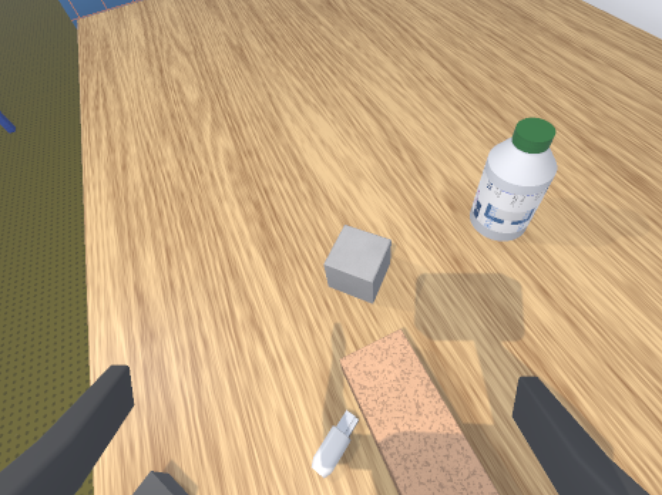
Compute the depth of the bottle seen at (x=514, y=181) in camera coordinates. 33.4 cm, roughly.
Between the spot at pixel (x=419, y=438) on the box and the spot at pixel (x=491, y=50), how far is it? Around 56 cm.
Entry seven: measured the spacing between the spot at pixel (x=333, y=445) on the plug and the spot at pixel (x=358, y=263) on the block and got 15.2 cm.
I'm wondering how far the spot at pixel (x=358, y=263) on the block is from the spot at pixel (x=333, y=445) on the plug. From what you told me, 15.2 cm.
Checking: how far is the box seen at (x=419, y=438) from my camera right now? That's 30.4 cm.
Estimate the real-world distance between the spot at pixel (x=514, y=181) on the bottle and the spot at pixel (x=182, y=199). Straight line: 39.2 cm.
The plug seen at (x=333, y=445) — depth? Depth: 33.1 cm.
